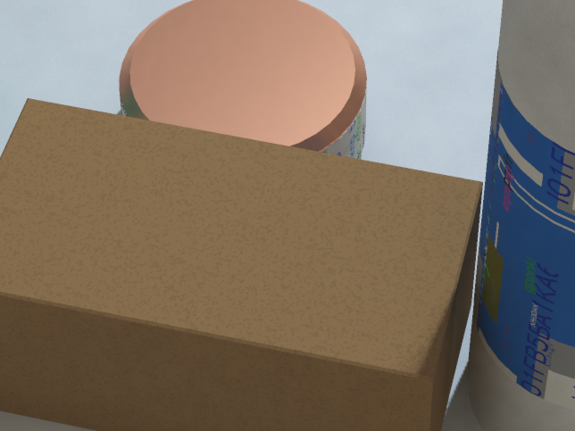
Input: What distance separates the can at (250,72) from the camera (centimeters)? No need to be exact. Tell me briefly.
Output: Depth: 69 cm.
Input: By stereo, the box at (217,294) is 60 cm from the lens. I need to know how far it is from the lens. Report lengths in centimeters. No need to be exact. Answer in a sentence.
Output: It's 60 cm away.
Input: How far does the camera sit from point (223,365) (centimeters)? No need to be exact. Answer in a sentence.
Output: That's 60 cm.
